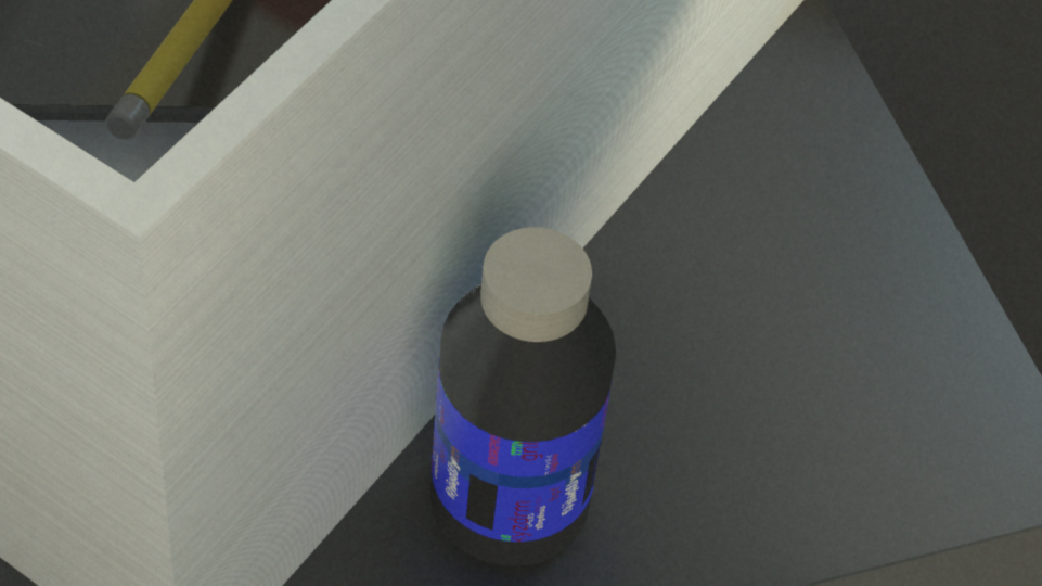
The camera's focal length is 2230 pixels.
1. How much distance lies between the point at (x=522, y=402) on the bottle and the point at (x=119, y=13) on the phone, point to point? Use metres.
0.235
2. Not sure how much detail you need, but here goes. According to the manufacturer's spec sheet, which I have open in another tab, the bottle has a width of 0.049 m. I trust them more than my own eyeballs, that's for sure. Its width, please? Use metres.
0.049
